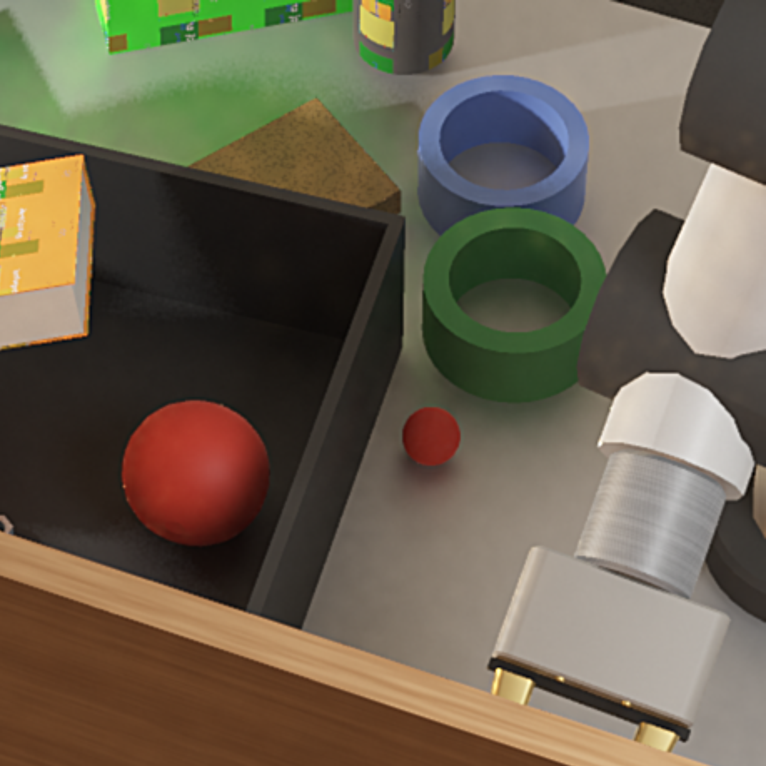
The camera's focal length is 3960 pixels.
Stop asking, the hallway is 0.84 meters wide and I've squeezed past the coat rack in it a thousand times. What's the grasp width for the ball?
The physical width of the ball comes out to 0.03 meters.
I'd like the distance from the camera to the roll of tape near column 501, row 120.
In camera coordinates, the roll of tape near column 501, row 120 has a depth of 2.37 meters.
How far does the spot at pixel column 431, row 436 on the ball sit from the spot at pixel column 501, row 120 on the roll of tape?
A straight line from the spot at pixel column 501, row 120 on the roll of tape to the spot at pixel column 431, row 436 on the ball would be 0.24 meters long.
